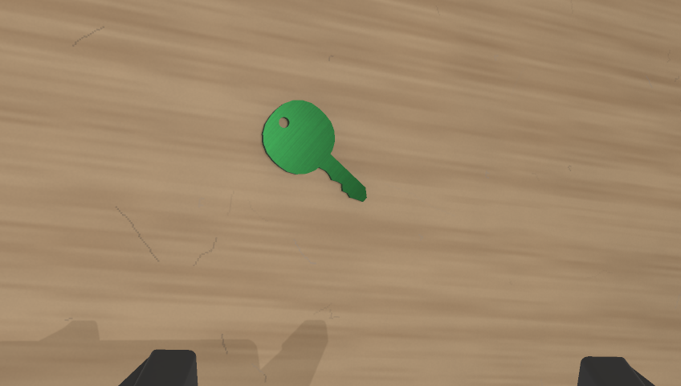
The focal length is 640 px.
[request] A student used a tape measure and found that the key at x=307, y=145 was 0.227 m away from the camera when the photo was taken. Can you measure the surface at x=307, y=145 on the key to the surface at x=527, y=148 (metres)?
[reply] 0.092 m
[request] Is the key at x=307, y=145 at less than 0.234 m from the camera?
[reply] yes
